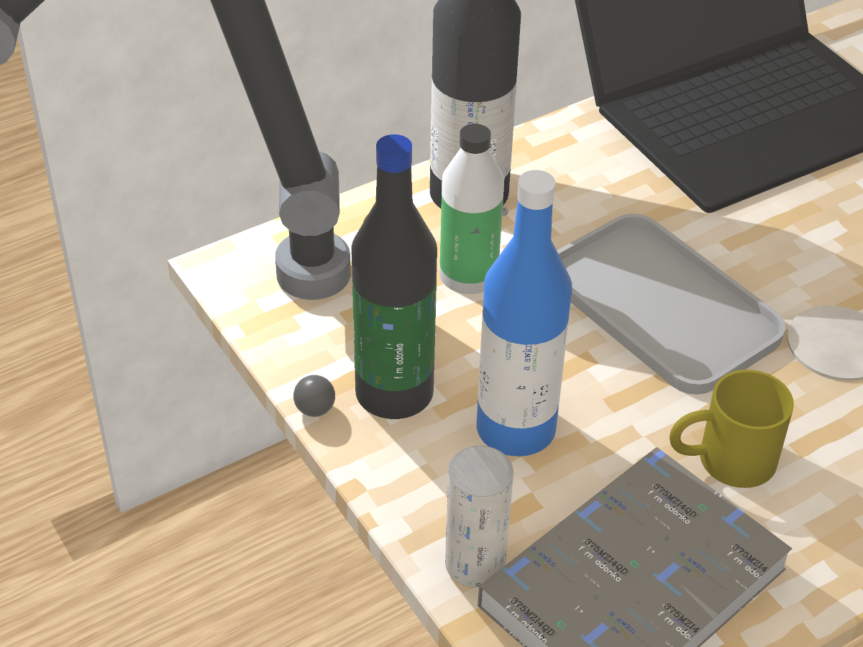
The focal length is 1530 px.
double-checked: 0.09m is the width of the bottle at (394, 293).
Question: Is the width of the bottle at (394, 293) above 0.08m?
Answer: yes

